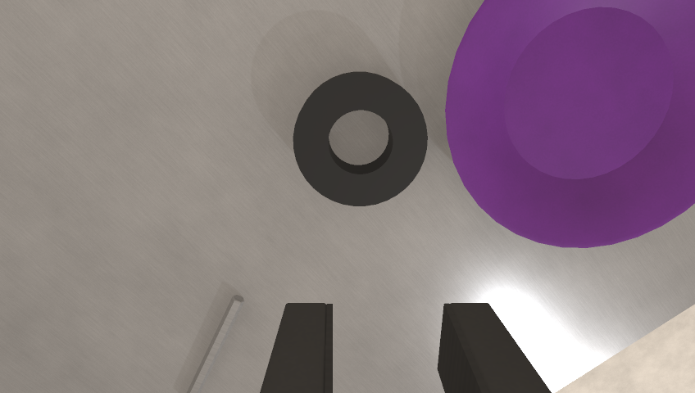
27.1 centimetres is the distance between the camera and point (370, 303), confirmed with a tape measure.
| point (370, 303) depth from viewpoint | 27.1 centimetres |
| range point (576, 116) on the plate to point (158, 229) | 23.5 centimetres |
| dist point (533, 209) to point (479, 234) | 3.4 centimetres |
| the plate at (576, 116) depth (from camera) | 23.4 centimetres |
